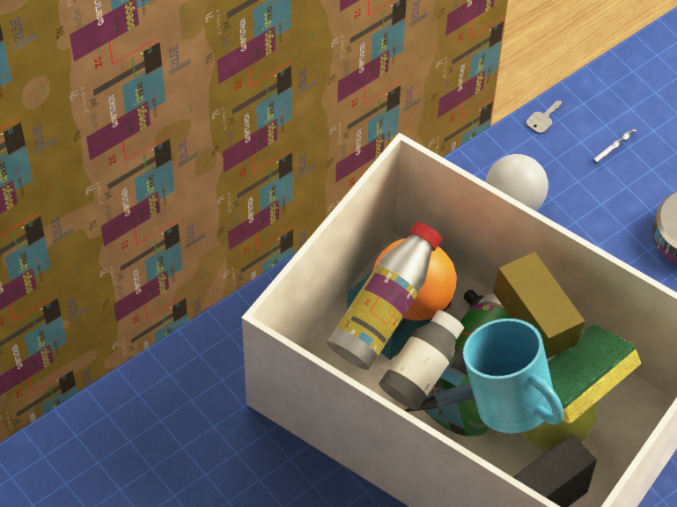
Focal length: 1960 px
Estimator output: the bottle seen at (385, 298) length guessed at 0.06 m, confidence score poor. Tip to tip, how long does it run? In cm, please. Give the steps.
Depth ≈ 184.2 cm
Edge pixels: (345, 359), (431, 227)
Size in the image = √((431 - 345)² + (359 - 227)²) = 158 px
Actual size = depth × size in the image / focal length = 184.2 × 158 / 1960 = 14.8 cm
